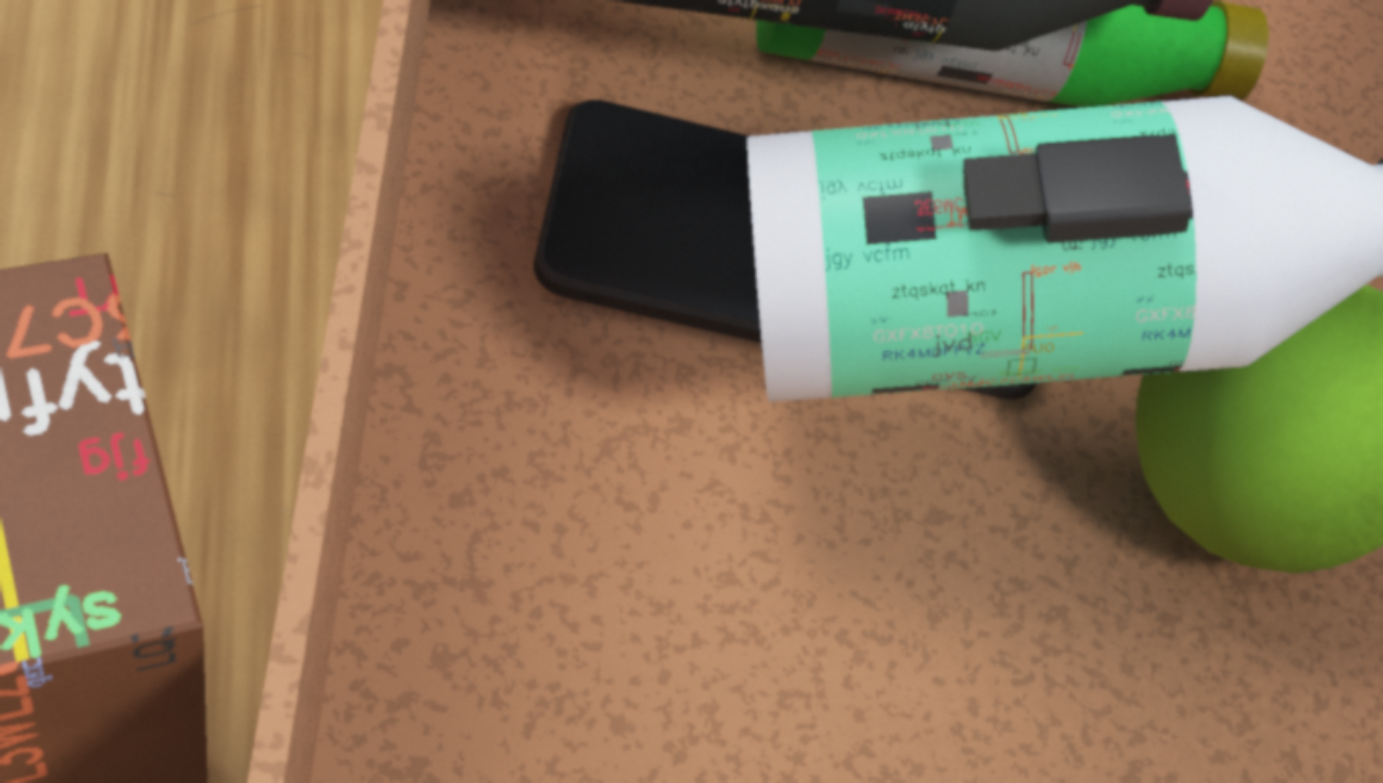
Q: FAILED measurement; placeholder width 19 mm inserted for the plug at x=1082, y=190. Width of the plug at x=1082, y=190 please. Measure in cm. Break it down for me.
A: Distance from the camera: about 38.7 cm
Edge pixels: (1072, 141), (1080, 241)
Size in the image = sqrt((1080 - 1072)^2 + (241 - 141)^2) = 100 px
Focal length: about 1810 px
Physical size = distance from the camera * size in the image / focal length = 38.7 * 100 / 1810 = 2.1 cm
